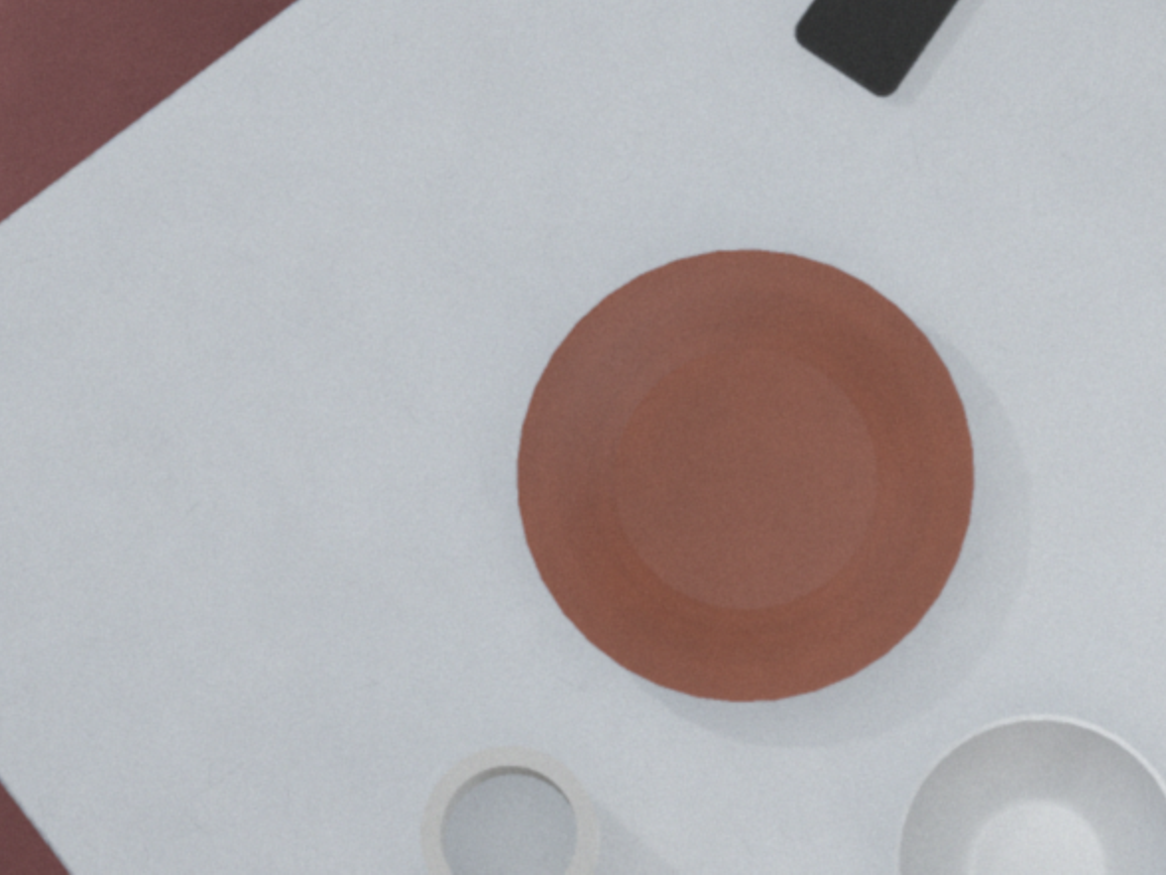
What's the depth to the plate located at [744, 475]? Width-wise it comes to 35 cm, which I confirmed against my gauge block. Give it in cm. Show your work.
Actual span = 35.0 cm (your figure)
Edges: (584, 636), (906, 315)
Span in pixels = √((906 − 584)² + (636 − 315)²) = 455 px
Focal length ≈ 5920 px
Distance = focal length × actual span ÷ span in pixels = 5920 × 35.0 ÷ 455 = 455.4 cm
